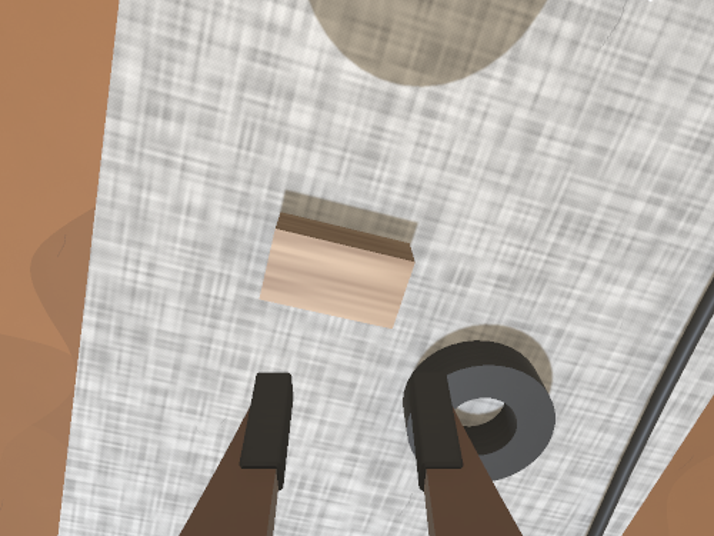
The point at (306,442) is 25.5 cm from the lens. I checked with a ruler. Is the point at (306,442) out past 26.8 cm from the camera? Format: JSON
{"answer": false}
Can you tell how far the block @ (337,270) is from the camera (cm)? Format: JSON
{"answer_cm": 19.9}
